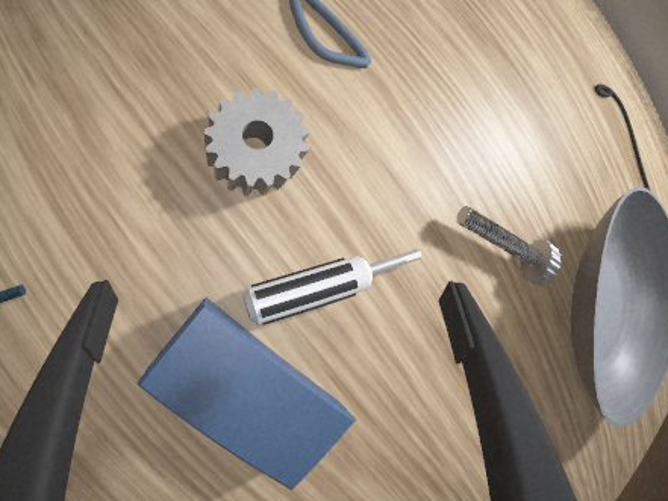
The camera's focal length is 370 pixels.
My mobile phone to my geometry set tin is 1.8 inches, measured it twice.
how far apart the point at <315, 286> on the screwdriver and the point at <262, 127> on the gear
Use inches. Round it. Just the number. 3
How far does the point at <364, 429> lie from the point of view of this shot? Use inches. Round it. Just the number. 8
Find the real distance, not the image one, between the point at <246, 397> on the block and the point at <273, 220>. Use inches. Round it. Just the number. 3
